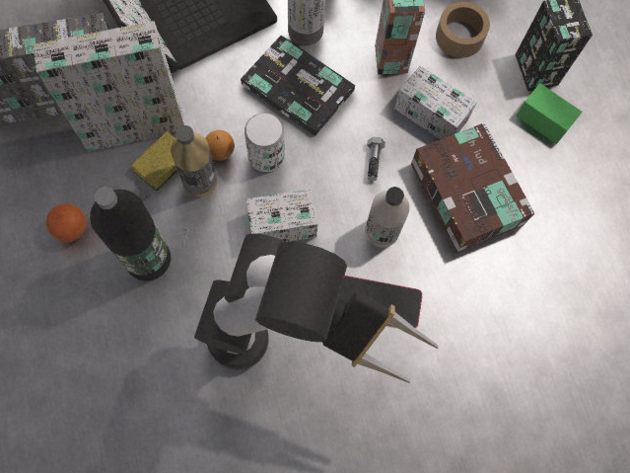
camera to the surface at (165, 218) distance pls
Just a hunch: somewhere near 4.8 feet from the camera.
Depth: 4.4 feet.
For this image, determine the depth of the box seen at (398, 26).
Maybe 4.2 feet.
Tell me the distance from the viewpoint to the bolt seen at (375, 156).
4.4 feet from the camera.
